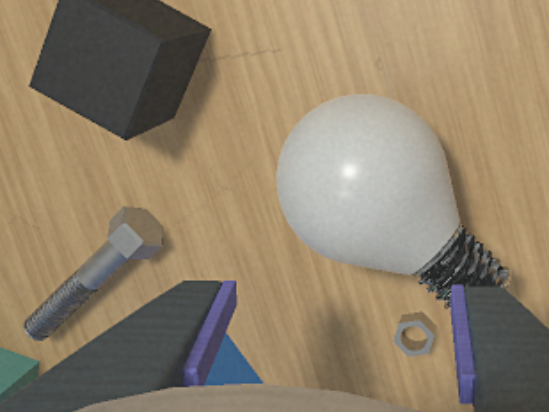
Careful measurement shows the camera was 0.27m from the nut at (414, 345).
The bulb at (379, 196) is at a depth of 0.207m.
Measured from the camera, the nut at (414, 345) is 0.27m away.
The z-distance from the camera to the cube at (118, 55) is 0.236m.
